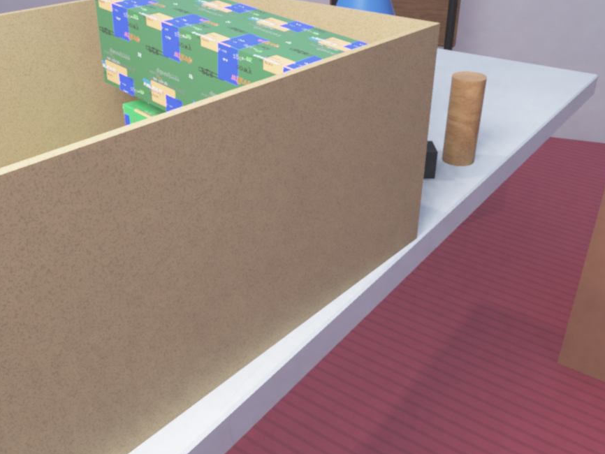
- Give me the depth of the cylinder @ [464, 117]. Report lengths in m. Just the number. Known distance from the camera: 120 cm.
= 1.2
